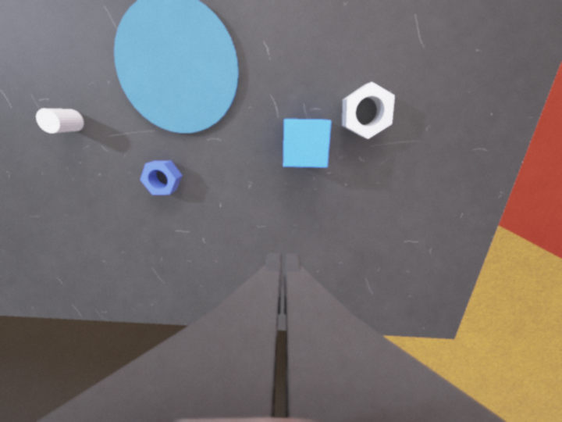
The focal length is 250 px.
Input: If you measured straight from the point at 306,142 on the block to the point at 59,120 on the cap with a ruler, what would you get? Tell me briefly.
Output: ~180 millimetres
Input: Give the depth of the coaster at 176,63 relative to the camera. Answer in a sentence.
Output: The depth is 181 millimetres.
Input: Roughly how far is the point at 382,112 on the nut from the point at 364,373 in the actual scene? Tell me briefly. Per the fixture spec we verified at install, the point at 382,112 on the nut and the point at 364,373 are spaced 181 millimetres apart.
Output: Straight line: 181 millimetres.
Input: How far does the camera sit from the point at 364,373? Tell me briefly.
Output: Depth: 40 millimetres.
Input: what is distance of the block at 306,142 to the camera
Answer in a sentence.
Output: The depth is 171 millimetres.
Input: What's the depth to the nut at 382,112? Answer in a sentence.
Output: It's 180 millimetres away.
